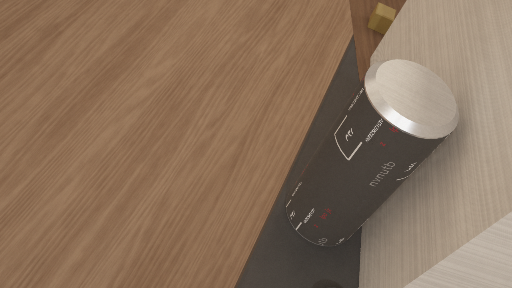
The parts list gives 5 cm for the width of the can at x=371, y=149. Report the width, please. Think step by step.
Actual size = 5.0 cm, as given
No estimate is needed, so the answer is 5.0 cm.
